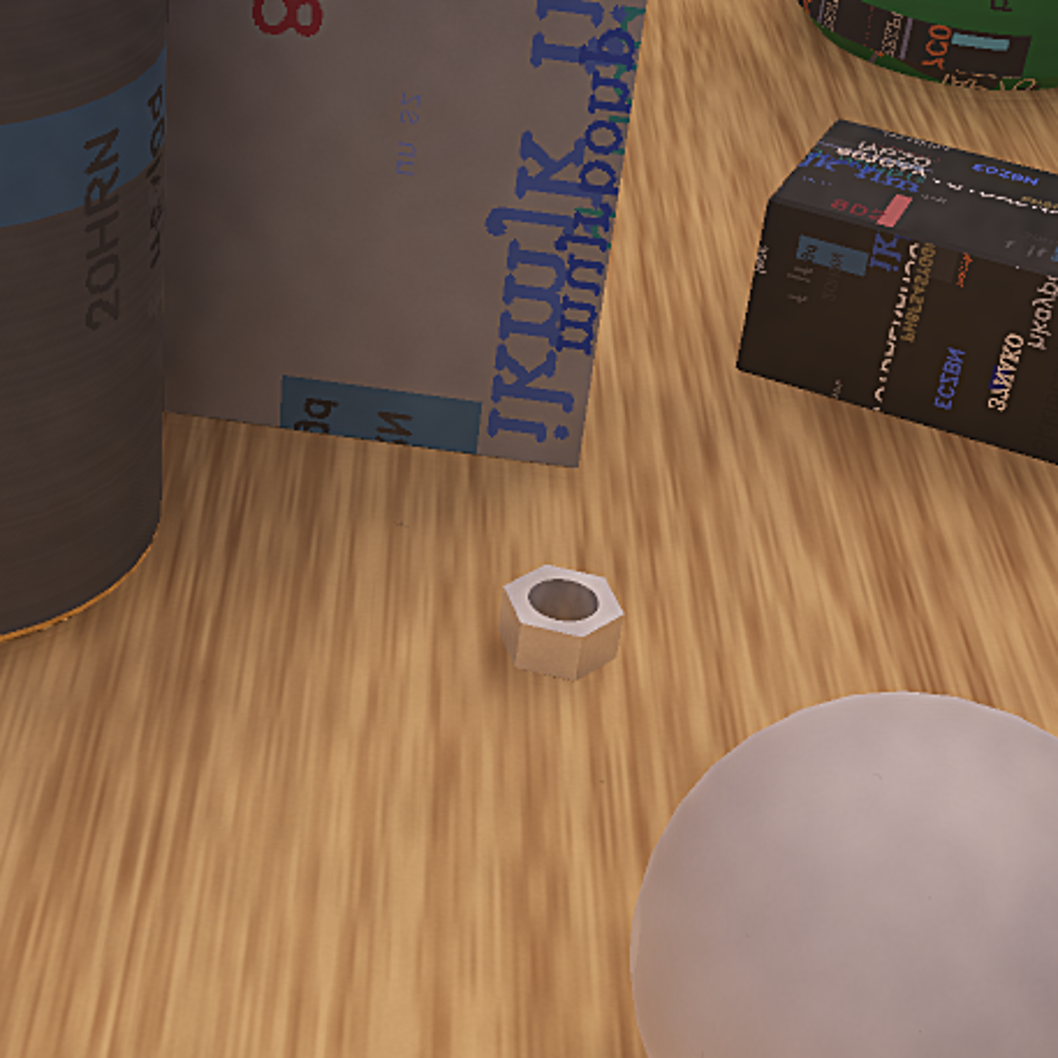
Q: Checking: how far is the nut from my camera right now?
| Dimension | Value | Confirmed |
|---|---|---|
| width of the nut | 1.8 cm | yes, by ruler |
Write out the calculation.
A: Real size = 1.8 cm (as stated)
Edge pixels: (501, 612), (620, 633)
Apparent size = √((620 - 501)² + (633 - 612)²) = 121 px
Focal length ≈ 2070 px
Distance from the camera = focal length × real size / apparent size = 2070 × 1.8 / 121 = 30.8 cm
